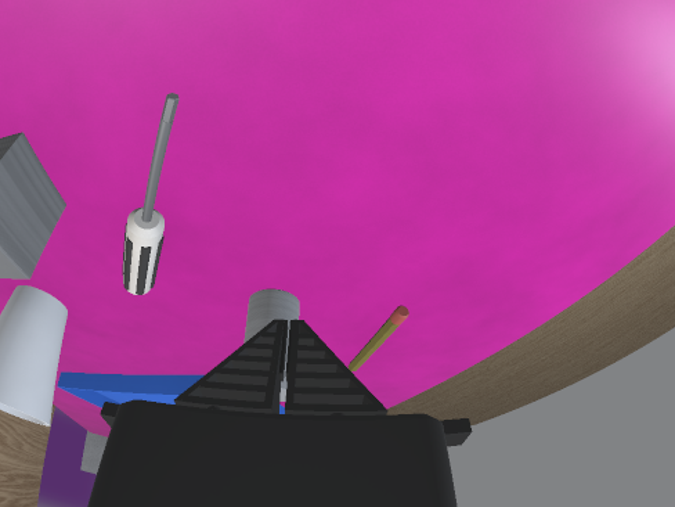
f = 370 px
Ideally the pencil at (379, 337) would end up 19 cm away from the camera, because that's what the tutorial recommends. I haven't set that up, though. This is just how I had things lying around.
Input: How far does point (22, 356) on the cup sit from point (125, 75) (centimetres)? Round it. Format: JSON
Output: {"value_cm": 22}
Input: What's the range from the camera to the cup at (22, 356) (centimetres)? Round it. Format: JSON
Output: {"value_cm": 19}
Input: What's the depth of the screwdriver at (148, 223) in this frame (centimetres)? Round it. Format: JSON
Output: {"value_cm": 16}
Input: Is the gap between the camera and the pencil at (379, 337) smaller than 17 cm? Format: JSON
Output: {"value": false}
